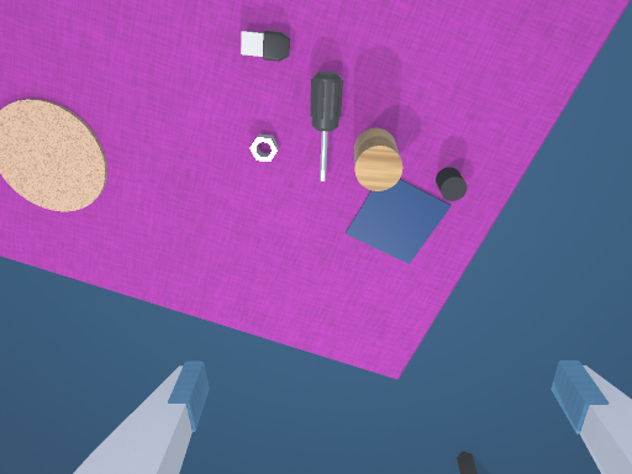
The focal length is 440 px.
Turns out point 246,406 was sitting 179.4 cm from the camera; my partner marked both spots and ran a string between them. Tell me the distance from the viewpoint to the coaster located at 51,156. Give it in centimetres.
37.5 cm
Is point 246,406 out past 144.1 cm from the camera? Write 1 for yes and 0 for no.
1
